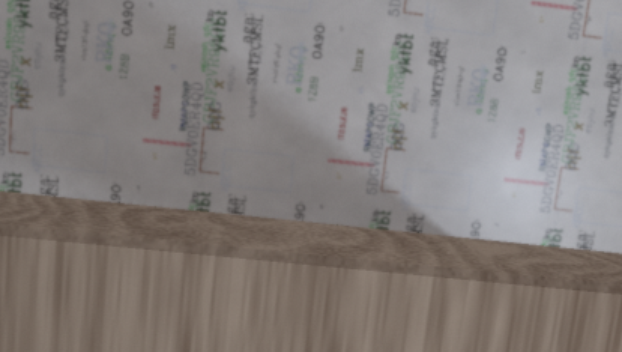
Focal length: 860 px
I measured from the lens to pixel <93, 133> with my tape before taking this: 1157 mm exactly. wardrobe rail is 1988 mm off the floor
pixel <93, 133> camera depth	1157 mm.
